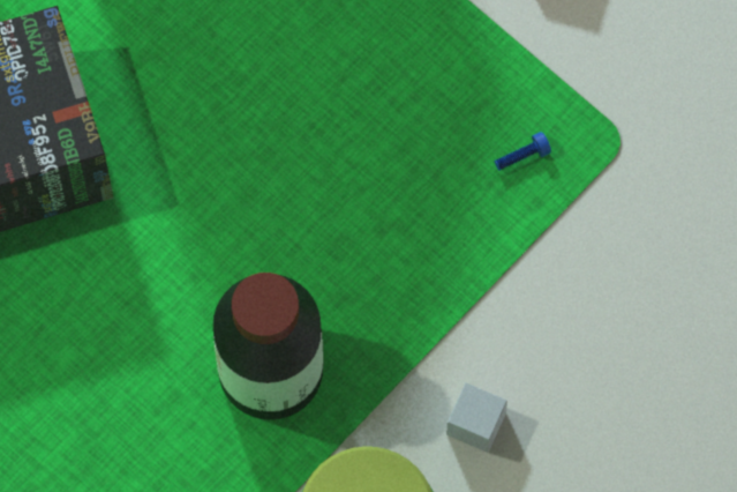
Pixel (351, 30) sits 200 centimeters from the camera.
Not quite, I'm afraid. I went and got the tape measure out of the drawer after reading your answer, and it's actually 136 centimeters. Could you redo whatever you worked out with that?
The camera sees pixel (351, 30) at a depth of 136 centimeters.
